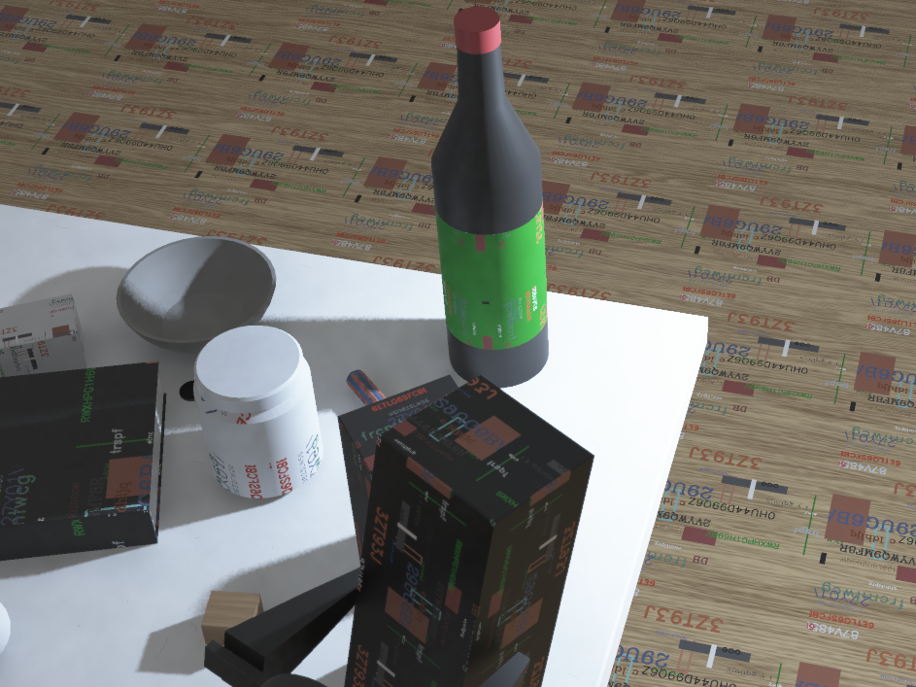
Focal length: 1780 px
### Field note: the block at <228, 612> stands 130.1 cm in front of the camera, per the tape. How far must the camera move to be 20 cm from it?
110.1 cm.

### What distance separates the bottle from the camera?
137.4 cm.

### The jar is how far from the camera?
134.5 cm.

